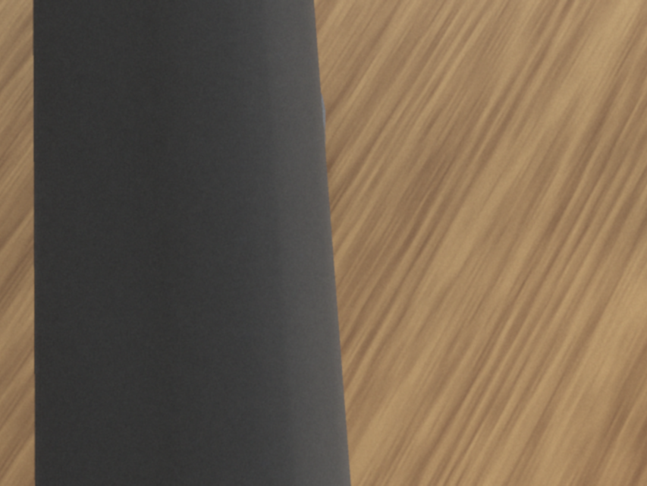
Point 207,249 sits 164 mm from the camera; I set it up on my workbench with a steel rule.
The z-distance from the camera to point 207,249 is 164 mm.
